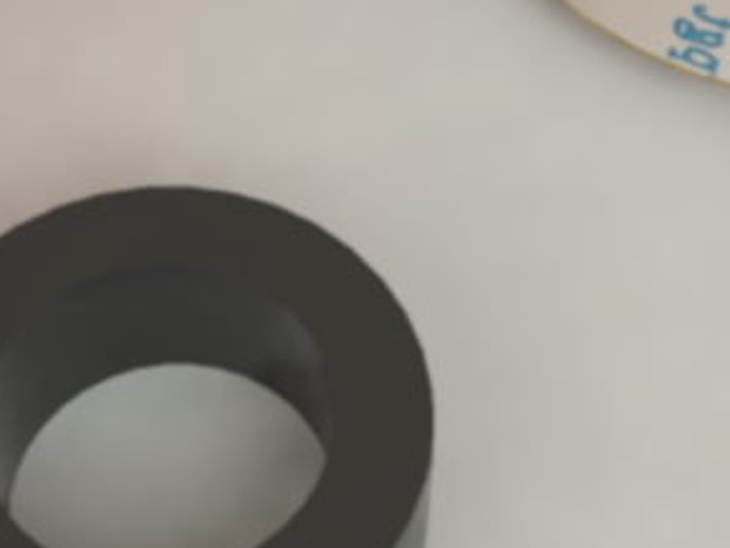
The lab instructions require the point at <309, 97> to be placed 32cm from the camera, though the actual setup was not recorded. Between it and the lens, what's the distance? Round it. Roughly 23cm
